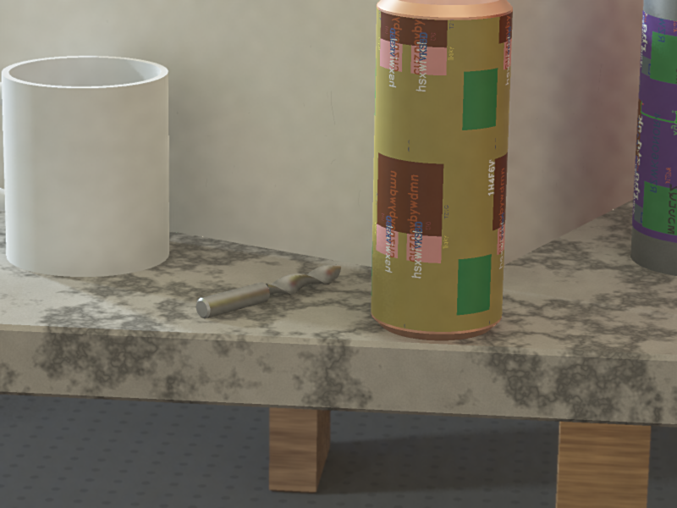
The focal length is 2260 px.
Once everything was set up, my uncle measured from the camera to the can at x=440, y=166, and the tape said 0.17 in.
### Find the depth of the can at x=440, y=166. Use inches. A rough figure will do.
Roughly 34 in. The 0.17 in figure must have the wrong number or unit.

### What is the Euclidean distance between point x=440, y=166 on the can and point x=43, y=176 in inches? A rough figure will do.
7 in

